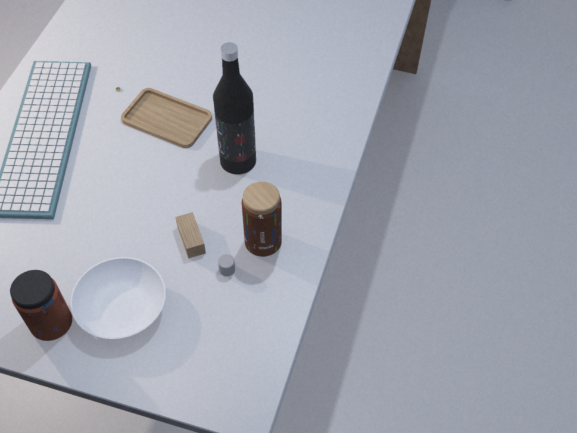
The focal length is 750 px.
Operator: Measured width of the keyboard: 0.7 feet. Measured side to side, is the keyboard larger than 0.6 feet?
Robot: Yes
